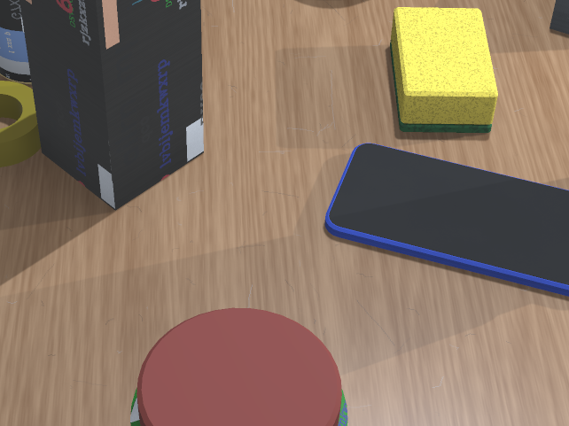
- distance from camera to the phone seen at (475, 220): 70.9 cm.
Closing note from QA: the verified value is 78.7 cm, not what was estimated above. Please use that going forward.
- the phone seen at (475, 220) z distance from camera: 78.7 cm.
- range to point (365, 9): 95.1 cm.
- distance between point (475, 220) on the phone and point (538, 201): 4.6 cm.
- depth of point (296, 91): 88.2 cm.
